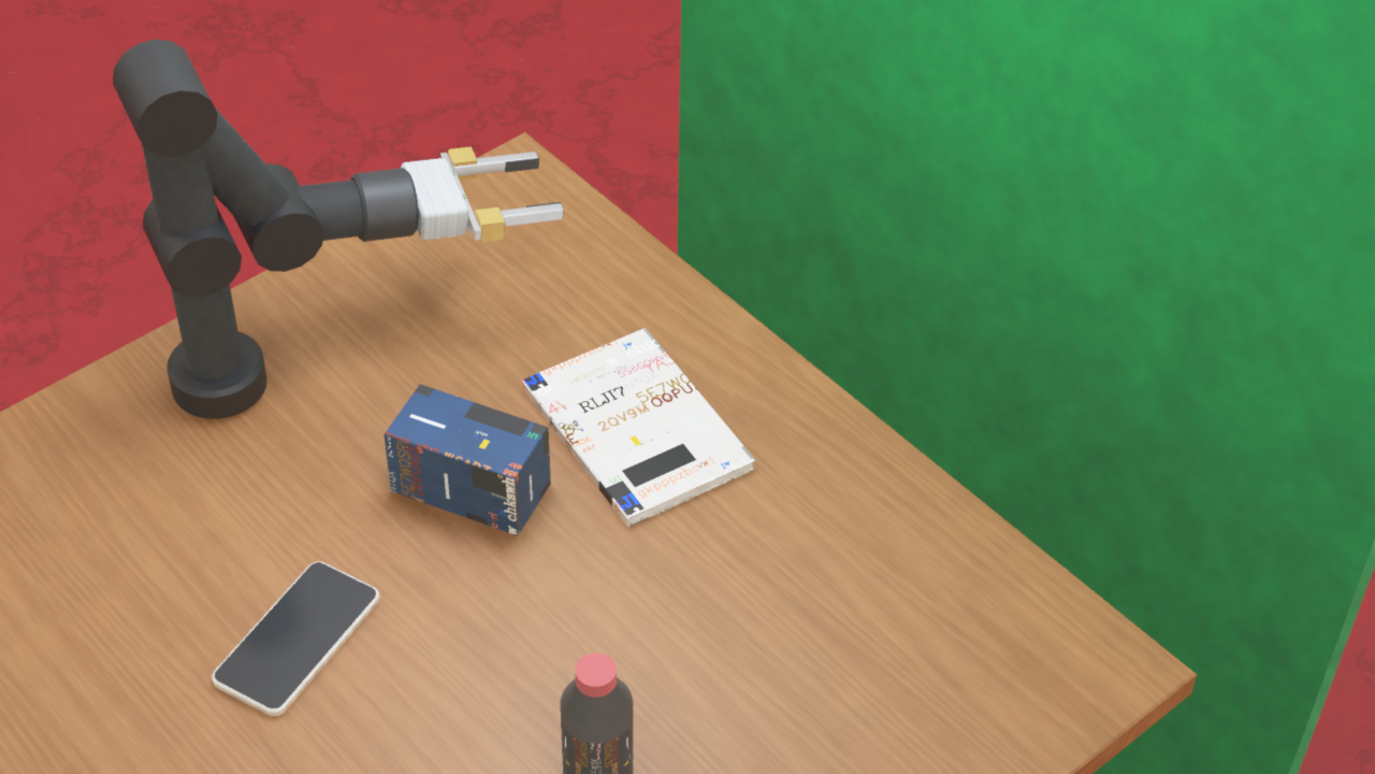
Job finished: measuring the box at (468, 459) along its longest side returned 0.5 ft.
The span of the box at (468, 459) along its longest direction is 0.5 ft.
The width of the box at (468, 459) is 0.3 ft.
